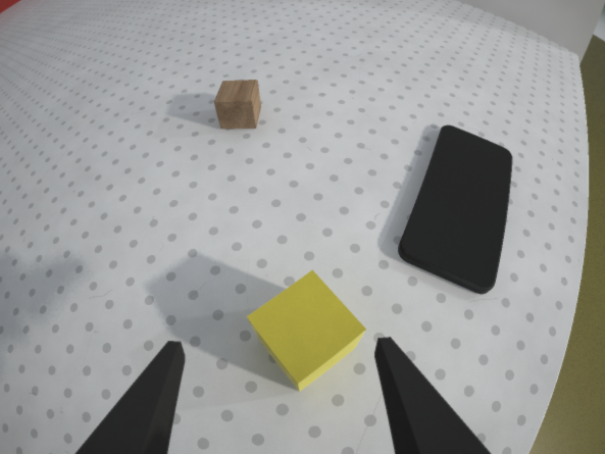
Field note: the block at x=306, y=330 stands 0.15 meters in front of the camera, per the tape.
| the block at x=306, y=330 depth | 0.15 meters |
